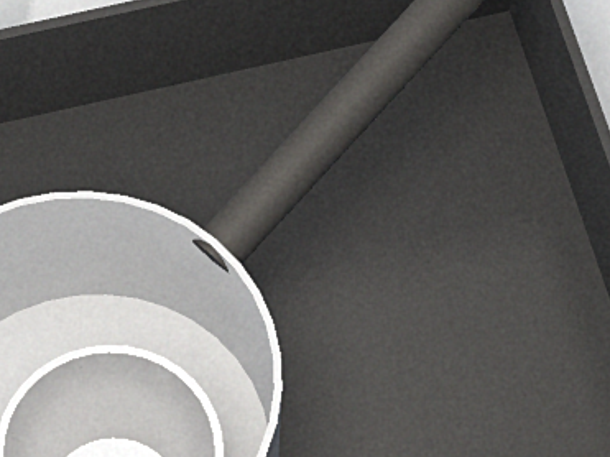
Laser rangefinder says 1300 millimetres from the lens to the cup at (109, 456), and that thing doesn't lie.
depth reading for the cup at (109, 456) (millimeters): 1300
